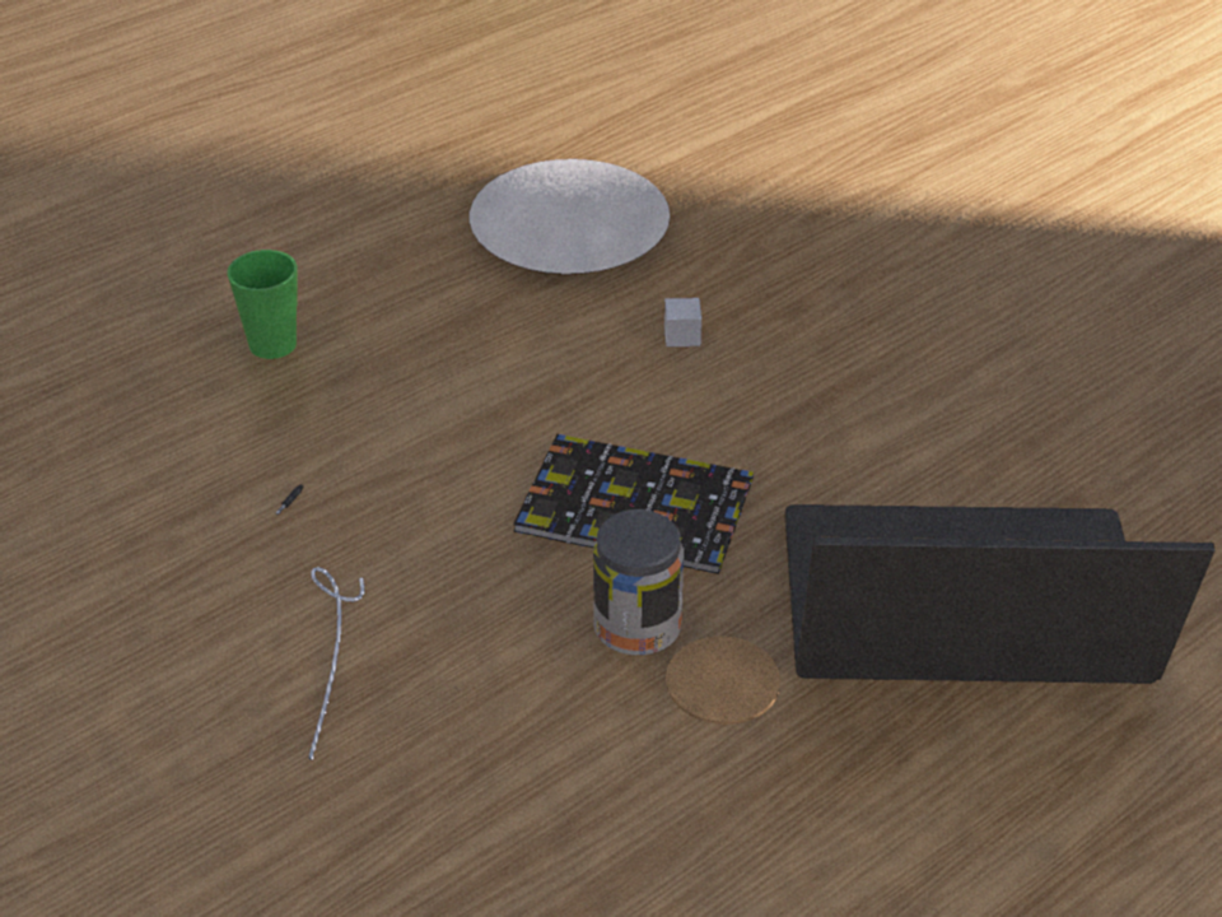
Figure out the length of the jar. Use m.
0.13 metres
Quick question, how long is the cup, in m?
0.11 metres
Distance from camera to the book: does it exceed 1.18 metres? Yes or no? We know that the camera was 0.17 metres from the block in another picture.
yes
